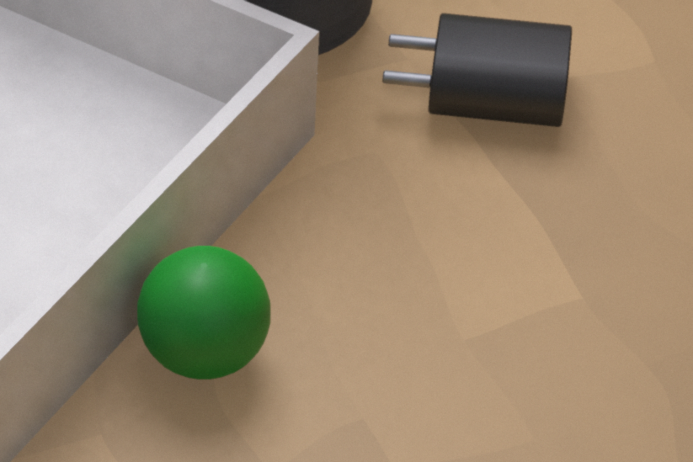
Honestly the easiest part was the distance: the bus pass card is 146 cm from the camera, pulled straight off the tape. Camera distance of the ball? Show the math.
Physical span ~ 3.9 cm
Endpoints: (137, 312), (270, 312)
Apparent span = 270 - 137 = 133 px
Focal length ~ 2360 px
Depth = focal length * physical span / apparent span = 2360 * 3.9 / 133 = 69.2 cm
